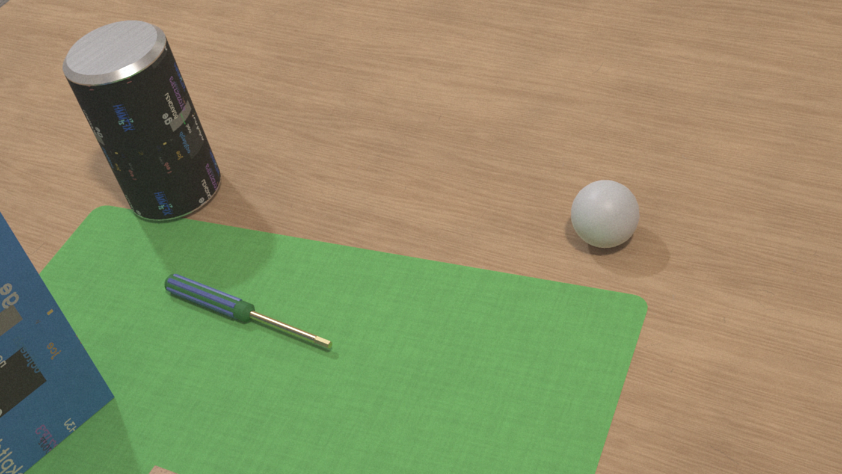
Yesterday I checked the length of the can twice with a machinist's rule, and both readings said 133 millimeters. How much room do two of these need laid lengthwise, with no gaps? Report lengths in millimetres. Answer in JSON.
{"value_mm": 266}
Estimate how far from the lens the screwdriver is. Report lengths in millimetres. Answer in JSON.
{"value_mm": 627}
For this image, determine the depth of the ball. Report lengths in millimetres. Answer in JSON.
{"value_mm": 597}
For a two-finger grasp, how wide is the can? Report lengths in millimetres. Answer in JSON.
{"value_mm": 64}
